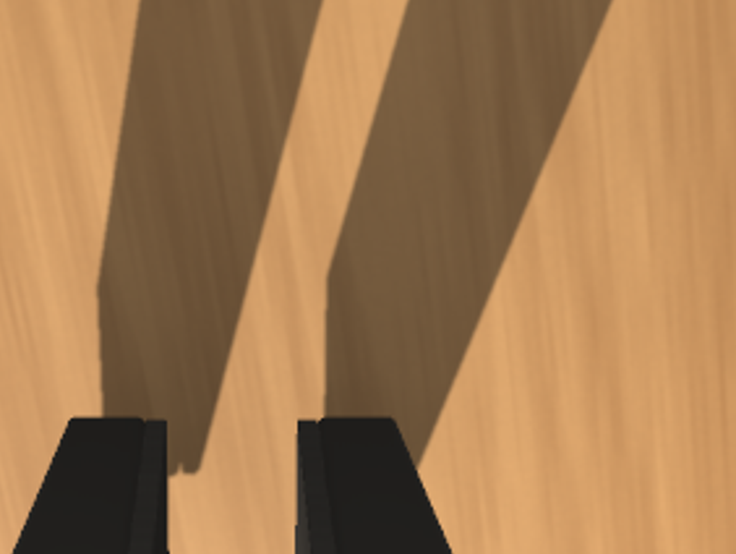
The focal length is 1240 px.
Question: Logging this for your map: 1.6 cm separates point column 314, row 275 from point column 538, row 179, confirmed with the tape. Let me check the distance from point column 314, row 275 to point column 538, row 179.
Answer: 1.6 cm

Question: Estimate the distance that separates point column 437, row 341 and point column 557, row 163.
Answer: ~1.5 cm

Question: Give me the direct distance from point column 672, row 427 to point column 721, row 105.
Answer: ~2.3 cm

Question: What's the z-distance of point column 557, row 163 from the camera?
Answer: ~8.2 cm

